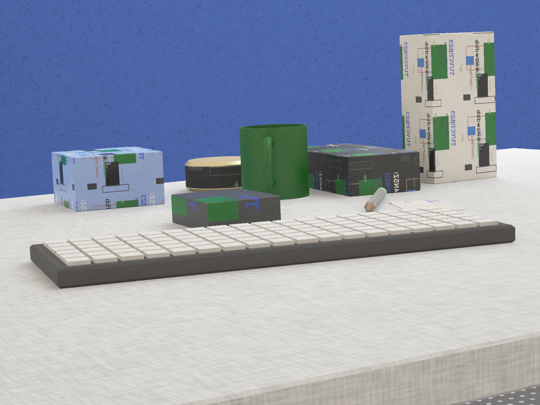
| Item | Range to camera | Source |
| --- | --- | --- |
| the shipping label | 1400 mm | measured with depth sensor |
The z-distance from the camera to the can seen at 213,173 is 1385 mm.
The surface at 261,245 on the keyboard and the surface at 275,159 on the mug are 408 mm apart.
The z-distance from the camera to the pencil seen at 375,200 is 1181 mm.
